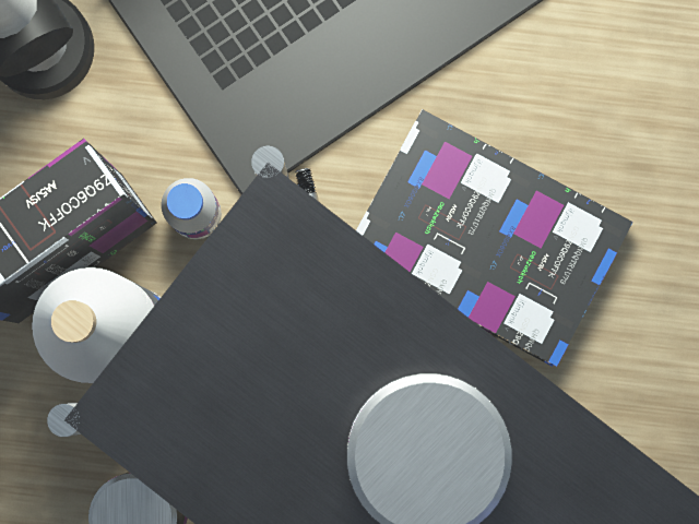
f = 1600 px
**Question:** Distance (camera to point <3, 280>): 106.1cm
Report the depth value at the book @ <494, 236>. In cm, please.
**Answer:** around 122.3cm

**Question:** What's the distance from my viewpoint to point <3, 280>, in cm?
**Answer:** 106.1cm

